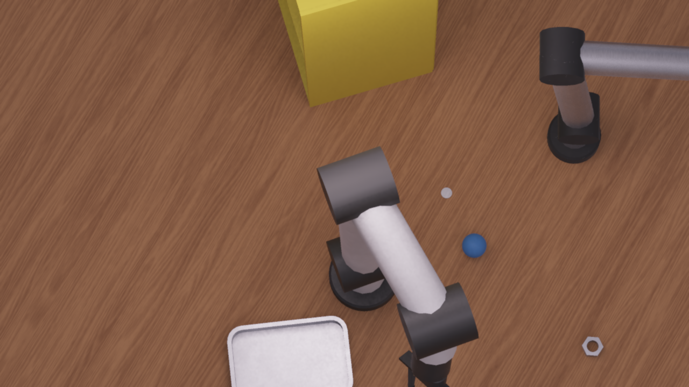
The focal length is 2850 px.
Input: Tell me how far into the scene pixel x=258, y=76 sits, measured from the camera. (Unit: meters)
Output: 5.06 metres
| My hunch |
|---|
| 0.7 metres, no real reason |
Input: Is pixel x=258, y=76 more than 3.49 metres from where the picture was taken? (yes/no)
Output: yes
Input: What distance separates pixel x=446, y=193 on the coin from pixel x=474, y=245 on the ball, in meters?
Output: 0.12 metres
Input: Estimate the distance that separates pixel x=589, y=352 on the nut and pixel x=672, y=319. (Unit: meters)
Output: 0.16 metres
